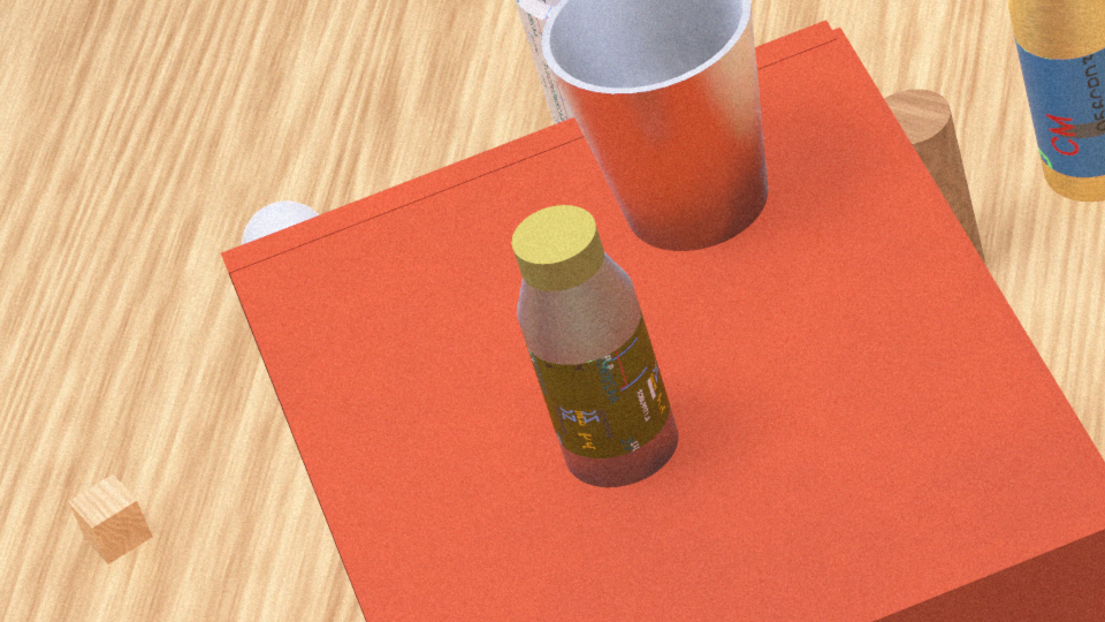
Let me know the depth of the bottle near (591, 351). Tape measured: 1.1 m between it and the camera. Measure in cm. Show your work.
Depth ≈ 110.0 cm (given)
So the depth is 110.0 cm.
